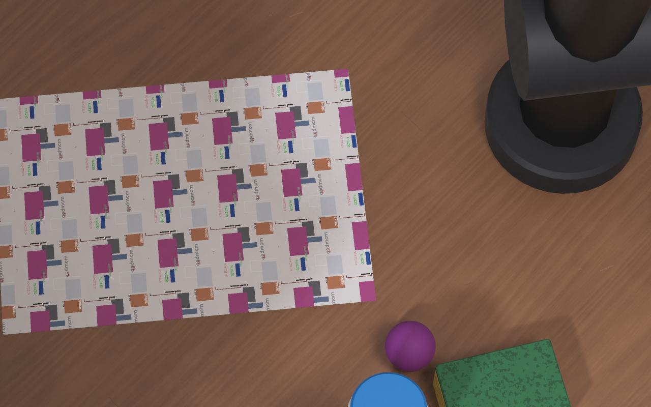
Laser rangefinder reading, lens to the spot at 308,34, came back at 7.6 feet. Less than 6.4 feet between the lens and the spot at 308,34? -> Nope.
